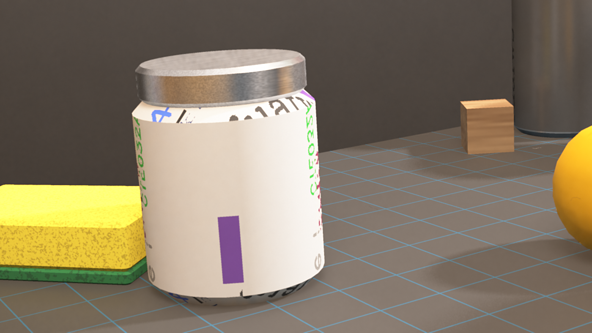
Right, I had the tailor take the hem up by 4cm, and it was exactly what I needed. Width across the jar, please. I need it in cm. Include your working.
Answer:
Distance from the camera ~ 41.4 cm
Edges: (139, 185), (319, 170)
Span in pixels = sqrt((319 - 139)**2 + (185 - 170)**2) = 181 px
Focal length ~ 990 px
Real span = distance from the camera * span in pixels / focal length = 41.4 * 181 / 990 = 7.6 cm
